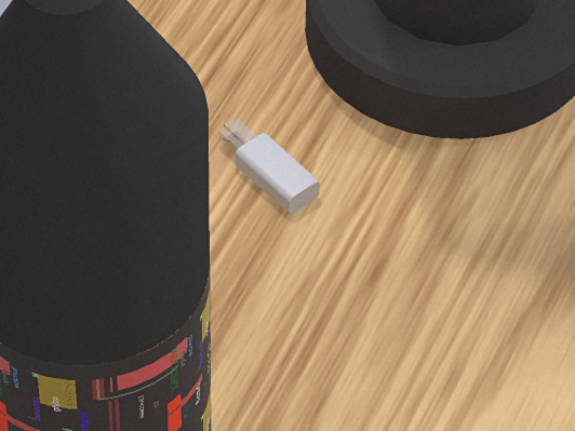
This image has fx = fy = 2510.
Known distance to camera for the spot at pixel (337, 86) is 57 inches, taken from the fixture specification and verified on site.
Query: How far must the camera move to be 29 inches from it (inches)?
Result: 28 inches
